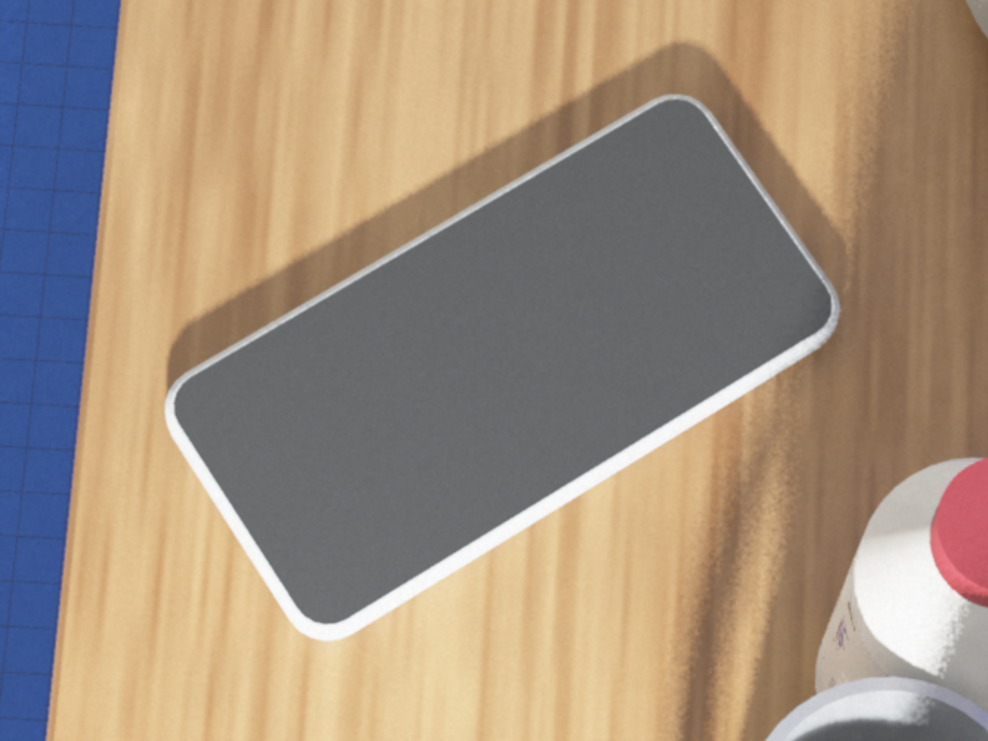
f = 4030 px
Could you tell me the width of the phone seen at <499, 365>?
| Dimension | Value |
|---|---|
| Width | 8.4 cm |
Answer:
8.4 cm
